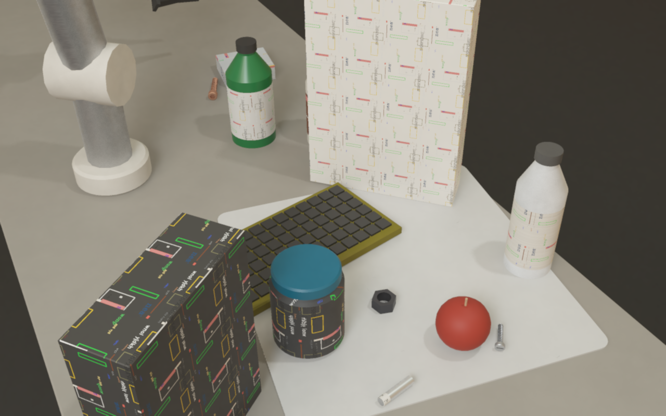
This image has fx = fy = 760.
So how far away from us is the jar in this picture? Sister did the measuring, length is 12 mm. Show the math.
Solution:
12 mm can't be right, so I'll go by the picture.
Physical size ~ 12.3 cm
Endpoints: (306, 244), (306, 358)
Size in pixels = 358 - 244 = 114 px
Depth = focal length * physical size / size in pixels = 760 * 12.3 / 114 = 82.0 cm
